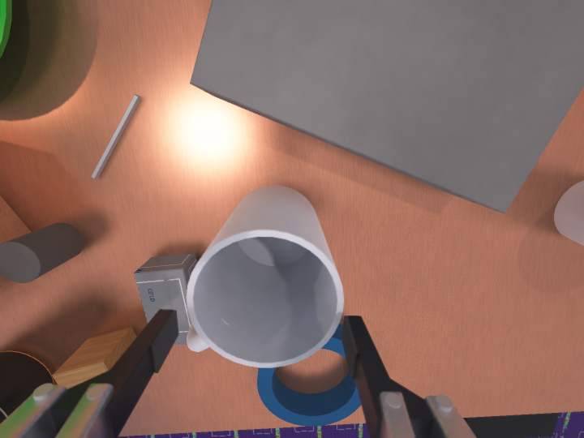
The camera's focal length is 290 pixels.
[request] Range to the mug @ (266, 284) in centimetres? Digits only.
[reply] 21.2
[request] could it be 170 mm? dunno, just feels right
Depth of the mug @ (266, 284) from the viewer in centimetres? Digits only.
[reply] 21.2
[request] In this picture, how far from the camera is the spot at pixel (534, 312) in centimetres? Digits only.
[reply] 26.5
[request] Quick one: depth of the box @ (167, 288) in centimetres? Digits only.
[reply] 21.8
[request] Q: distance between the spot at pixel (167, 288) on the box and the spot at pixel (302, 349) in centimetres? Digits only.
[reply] 12.7
